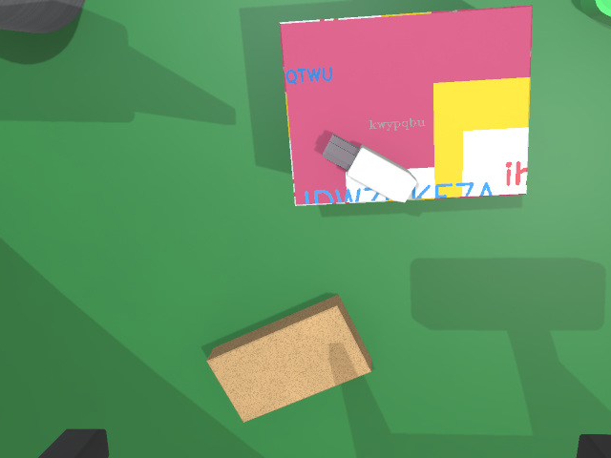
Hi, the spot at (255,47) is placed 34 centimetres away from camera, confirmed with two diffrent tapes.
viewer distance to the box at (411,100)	26.5 centimetres
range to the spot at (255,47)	34 centimetres
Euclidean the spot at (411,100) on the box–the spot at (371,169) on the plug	4 centimetres
